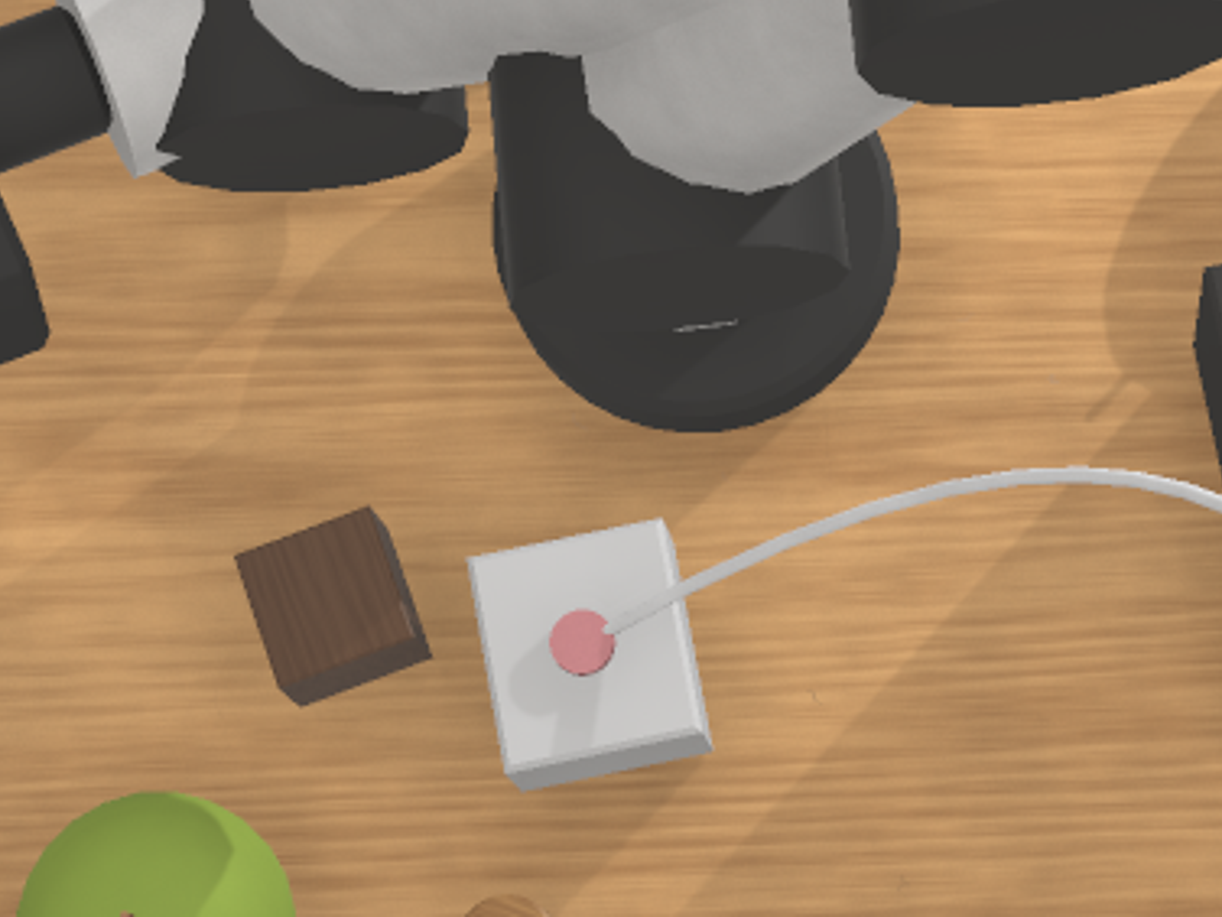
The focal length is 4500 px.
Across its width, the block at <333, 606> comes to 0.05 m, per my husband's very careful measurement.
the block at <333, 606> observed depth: 1.49 m
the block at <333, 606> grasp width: 0.05 m
